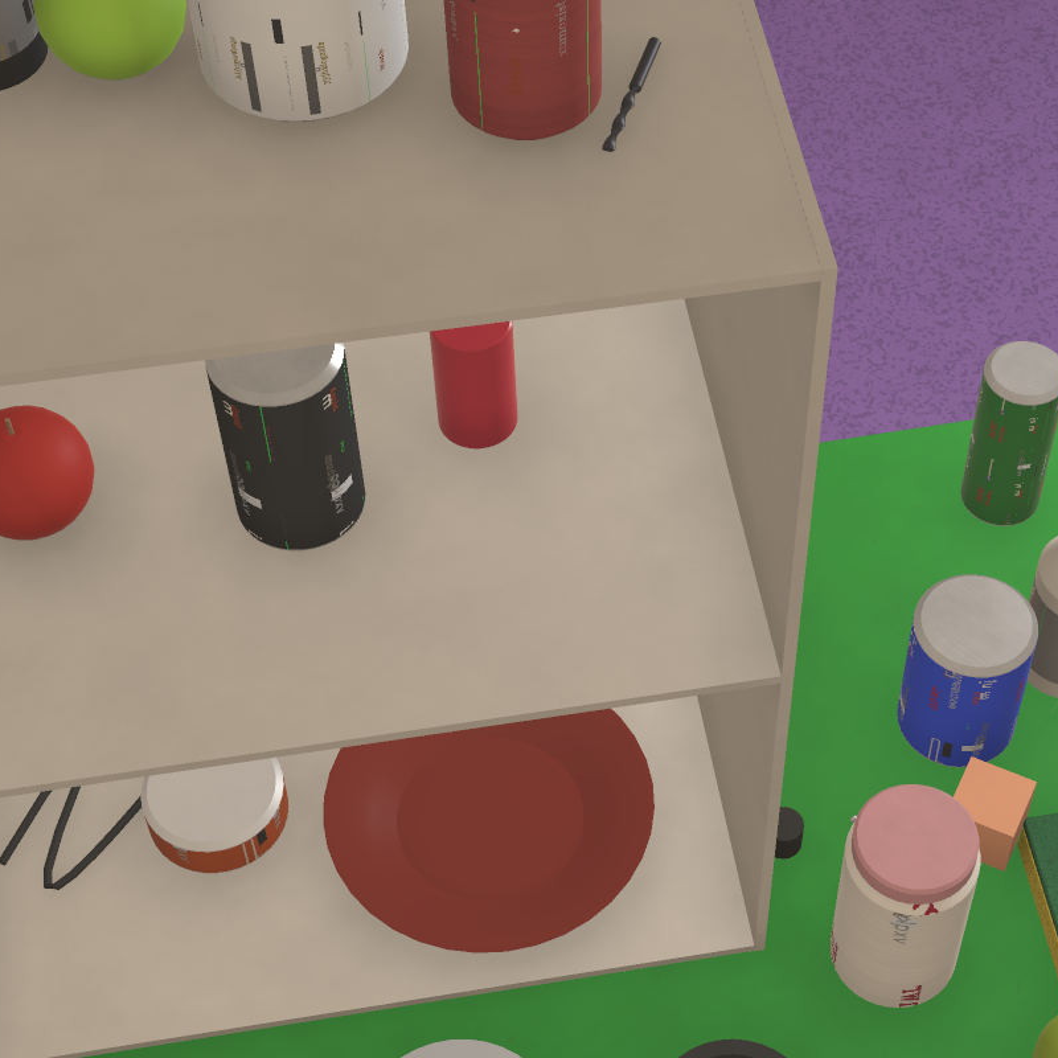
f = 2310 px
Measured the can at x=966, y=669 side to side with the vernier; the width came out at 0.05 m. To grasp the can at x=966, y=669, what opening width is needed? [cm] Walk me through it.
Physical size = 5.0 cm (given)
No estimate is needed, so the answer is 5.0 cm.
